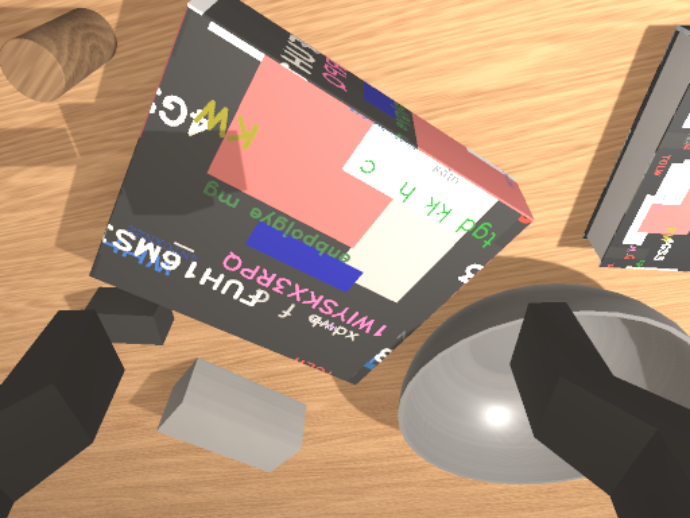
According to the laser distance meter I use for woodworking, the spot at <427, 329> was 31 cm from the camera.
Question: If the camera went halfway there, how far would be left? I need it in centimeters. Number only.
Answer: 15.5

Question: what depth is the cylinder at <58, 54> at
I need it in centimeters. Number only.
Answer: 16.6

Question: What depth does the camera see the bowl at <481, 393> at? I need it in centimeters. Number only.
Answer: 33.6

